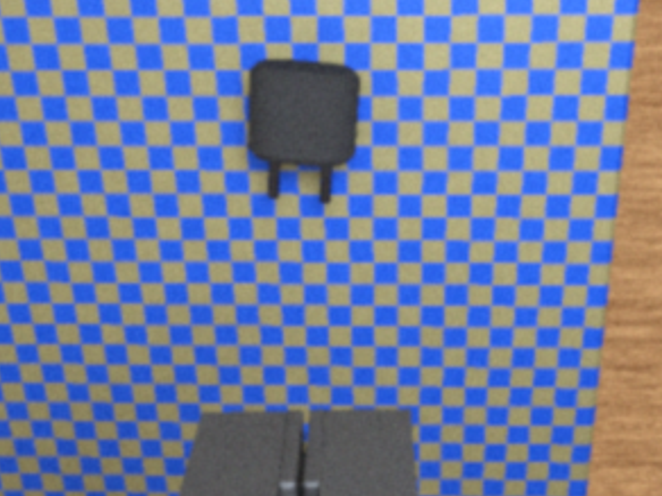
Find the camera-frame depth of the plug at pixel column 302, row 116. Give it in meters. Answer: around 0.317 m
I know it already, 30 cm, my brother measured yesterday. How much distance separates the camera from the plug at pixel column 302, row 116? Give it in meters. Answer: 0.3 m
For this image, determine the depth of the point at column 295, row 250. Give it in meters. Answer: around 0.344 m
